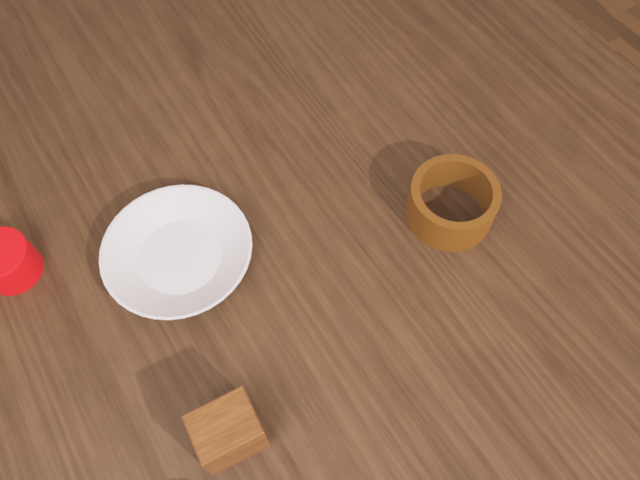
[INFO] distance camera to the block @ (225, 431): 49.5 cm.
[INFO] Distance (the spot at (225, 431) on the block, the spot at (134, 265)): 22.3 cm.
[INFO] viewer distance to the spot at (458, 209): 66.9 cm.
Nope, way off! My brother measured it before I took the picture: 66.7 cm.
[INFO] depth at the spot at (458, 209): 66.7 cm.
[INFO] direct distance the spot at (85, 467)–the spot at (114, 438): 3.3 cm.
